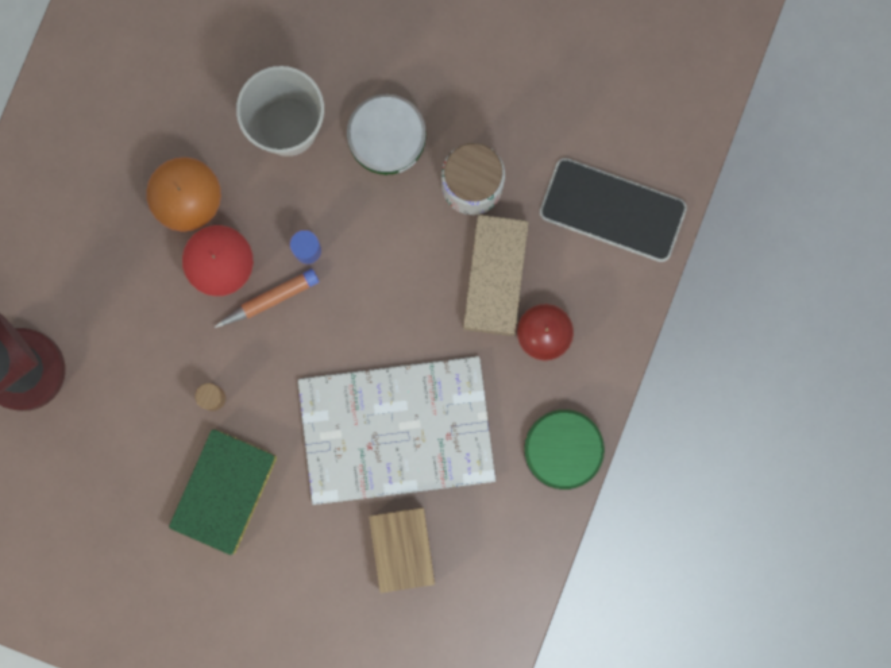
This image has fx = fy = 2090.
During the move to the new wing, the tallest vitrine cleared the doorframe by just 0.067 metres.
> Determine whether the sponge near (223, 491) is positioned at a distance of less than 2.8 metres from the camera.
Yes.
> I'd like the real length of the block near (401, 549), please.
Roughly 0.08 metres.
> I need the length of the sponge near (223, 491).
Roughly 0.11 metres.
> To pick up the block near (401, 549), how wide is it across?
Roughly 0.06 metres.
